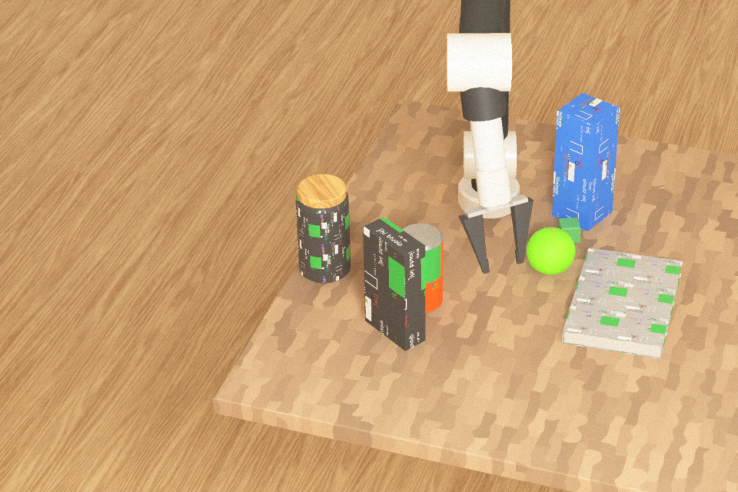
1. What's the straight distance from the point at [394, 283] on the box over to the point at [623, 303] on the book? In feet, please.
1.1 feet
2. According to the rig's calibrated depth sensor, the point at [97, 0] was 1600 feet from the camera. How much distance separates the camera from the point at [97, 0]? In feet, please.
That 1600 feet doesn't fit this picture. I'd estimate 17.1 feet.
